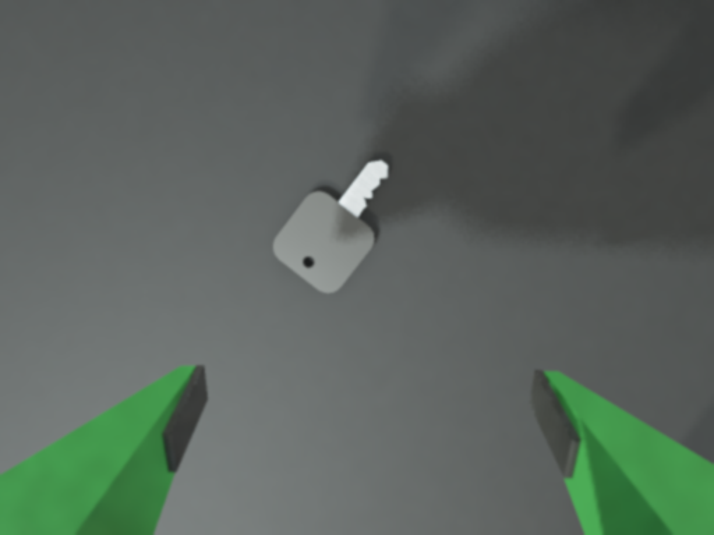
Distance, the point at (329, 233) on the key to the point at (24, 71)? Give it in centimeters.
11.6

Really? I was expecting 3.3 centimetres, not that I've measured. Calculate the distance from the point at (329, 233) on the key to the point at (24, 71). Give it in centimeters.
11.6

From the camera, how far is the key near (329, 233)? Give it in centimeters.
17.1

